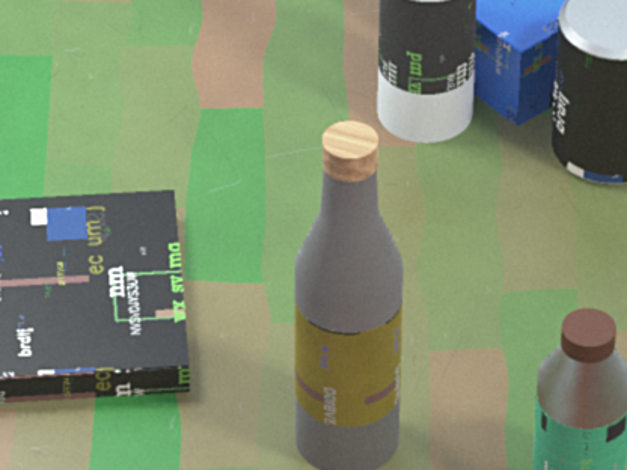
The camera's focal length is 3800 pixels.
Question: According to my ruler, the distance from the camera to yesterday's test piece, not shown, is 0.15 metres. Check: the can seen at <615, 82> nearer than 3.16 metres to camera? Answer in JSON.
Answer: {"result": true}

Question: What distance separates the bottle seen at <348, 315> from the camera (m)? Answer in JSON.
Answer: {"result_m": 2.09}

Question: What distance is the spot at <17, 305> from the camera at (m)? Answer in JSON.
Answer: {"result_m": 2.24}

